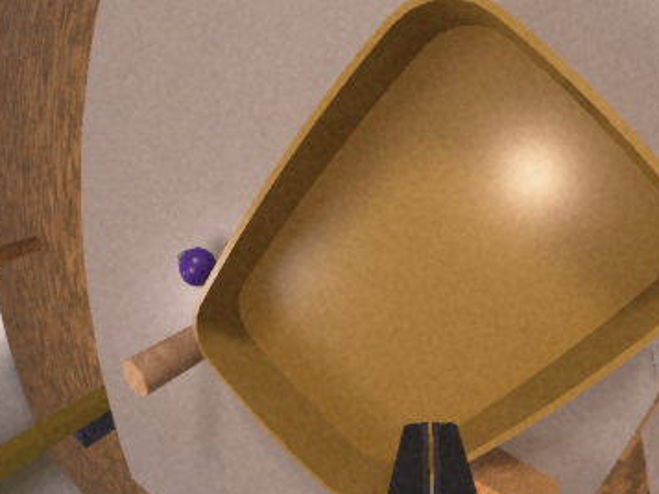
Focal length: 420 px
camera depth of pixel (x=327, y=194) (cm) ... 25.4
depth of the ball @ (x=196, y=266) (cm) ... 30.2
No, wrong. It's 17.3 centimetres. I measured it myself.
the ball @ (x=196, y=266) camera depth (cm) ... 17.3
